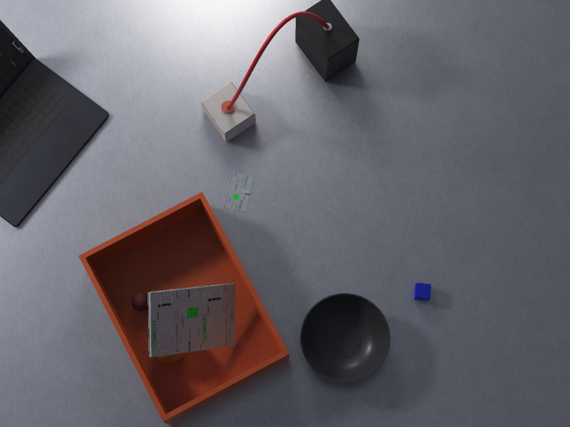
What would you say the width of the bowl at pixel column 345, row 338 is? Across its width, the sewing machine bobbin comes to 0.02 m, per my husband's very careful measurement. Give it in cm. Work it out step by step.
Distance from the camera ≈ 268.5 cm
Opposite edges: (300, 338), (390, 338)
Size in the image = 390 - 300 = 90 px
Focal length ≈ 1230 px
Real size = distance from the camera · size in the image / focal length = 268.5 · 90 / 1230 = 19.6 cm
